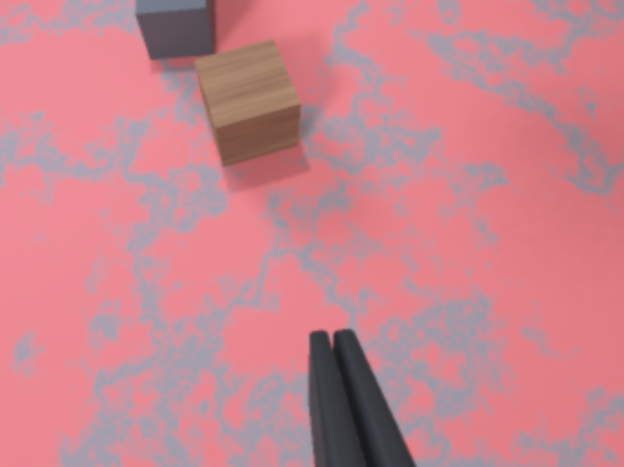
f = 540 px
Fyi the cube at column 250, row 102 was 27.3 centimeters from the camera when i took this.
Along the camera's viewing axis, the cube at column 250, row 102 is 27.3 centimeters out.
